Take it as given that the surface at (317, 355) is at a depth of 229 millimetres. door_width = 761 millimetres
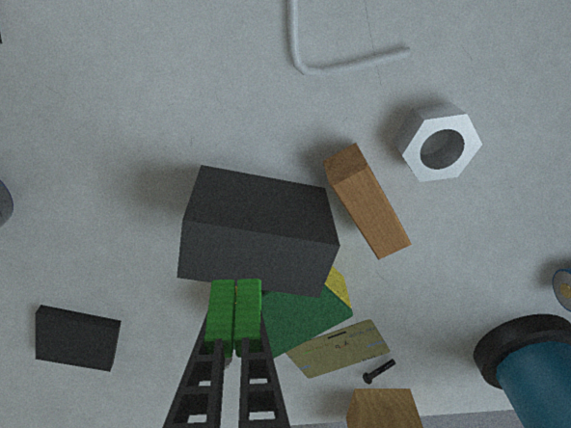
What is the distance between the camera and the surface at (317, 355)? 229 millimetres
